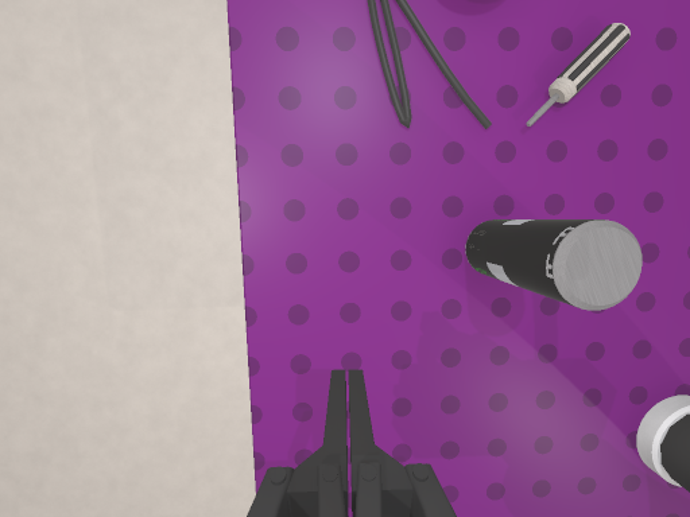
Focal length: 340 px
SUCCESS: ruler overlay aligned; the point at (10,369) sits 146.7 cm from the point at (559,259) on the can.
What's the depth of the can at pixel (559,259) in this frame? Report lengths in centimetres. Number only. 19.3
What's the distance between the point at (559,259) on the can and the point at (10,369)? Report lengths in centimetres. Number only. 146.7
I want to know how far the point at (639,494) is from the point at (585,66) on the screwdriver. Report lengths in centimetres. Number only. 43.7
